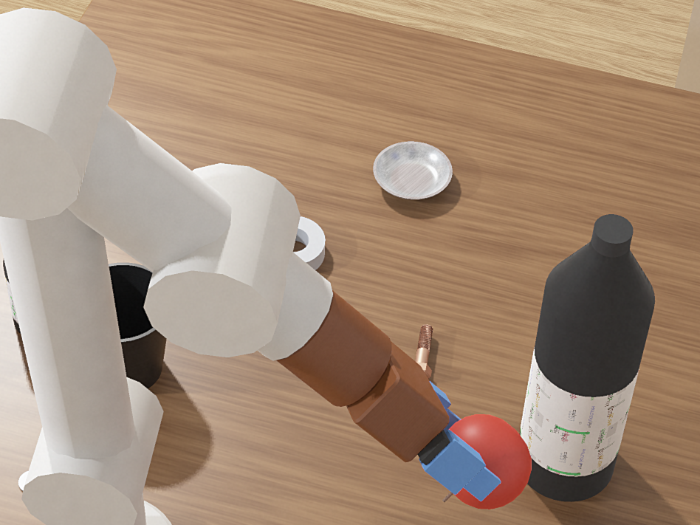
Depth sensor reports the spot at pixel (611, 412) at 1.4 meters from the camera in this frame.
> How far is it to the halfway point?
0.7 meters
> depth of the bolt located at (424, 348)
Approx. 1.58 meters
